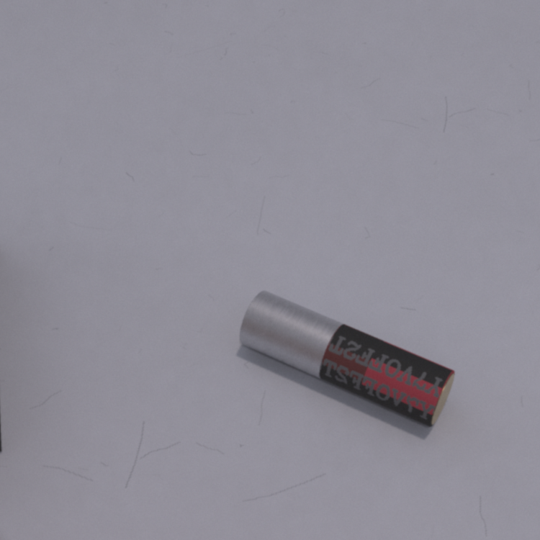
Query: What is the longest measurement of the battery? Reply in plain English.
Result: About 66 millimeters.
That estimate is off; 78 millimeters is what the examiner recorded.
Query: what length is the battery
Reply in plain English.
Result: The answer is 78 millimeters.
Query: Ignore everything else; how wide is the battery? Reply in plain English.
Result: 21 millimeters
